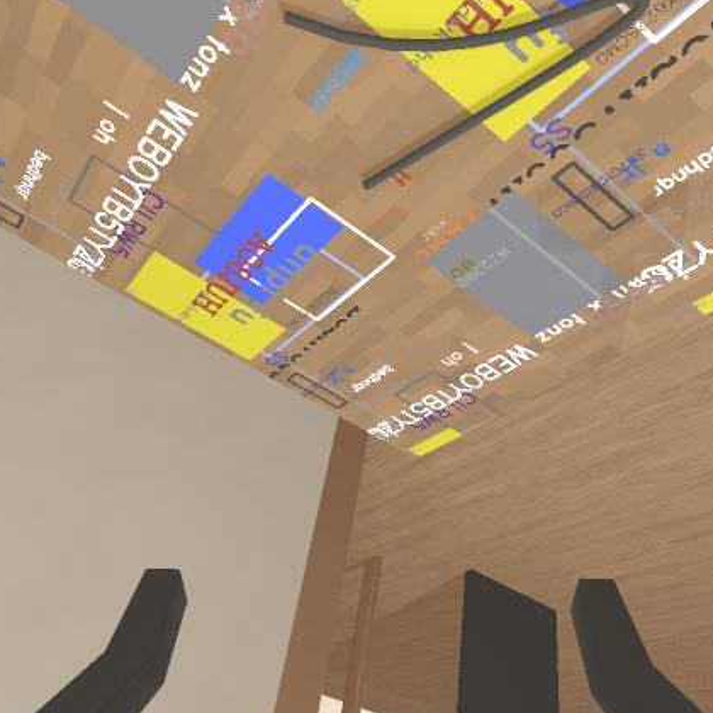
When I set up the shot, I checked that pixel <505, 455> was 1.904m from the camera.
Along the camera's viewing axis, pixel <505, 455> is 1.904m out.
